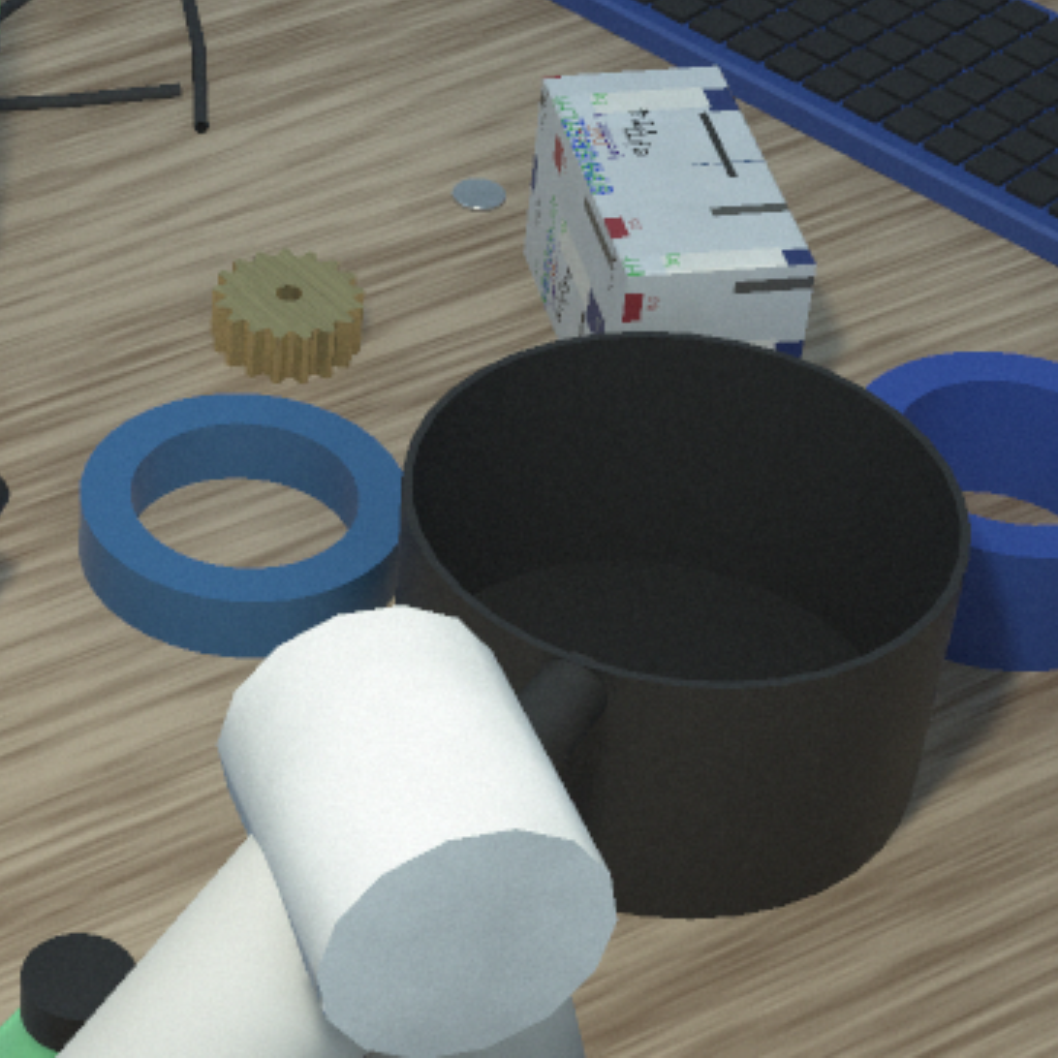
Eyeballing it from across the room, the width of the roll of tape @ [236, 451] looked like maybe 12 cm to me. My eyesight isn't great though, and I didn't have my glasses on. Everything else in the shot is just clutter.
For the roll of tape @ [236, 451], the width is 10 cm.
